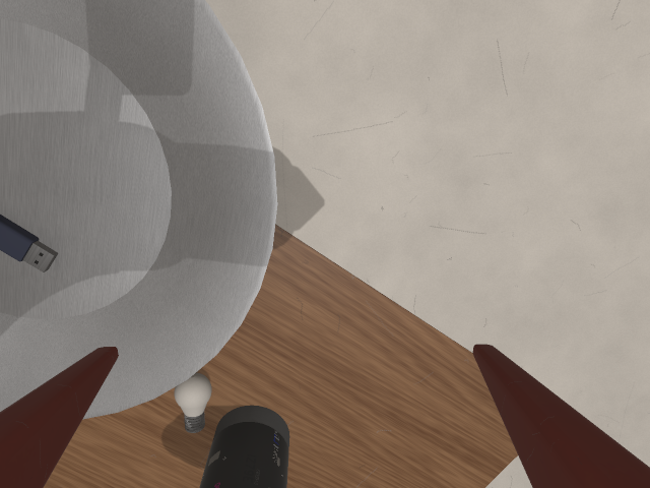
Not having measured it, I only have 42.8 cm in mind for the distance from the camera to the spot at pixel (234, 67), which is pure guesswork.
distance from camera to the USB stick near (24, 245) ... 22.8 cm
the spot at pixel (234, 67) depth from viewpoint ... 19.7 cm
